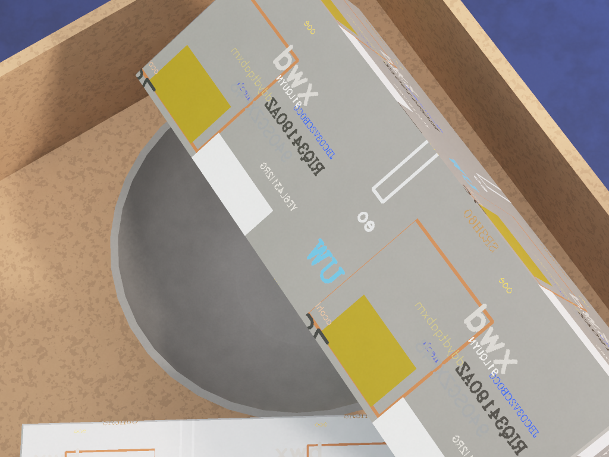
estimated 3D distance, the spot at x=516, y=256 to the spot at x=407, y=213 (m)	0.04
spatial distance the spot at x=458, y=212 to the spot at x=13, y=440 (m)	0.229
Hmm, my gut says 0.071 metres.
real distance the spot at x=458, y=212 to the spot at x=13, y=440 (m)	0.229
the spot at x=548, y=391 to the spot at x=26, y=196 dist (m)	0.283
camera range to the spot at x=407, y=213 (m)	0.534
